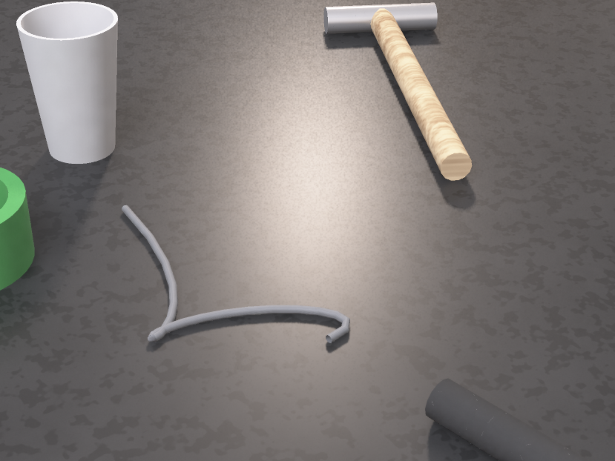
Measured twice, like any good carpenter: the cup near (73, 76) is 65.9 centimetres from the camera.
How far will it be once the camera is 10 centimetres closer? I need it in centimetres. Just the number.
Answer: 55.9
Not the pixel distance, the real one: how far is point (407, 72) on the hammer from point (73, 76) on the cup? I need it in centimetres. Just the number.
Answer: 24.8
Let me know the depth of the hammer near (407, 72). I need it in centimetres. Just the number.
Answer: 77.8
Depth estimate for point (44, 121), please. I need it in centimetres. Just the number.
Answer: 68.9
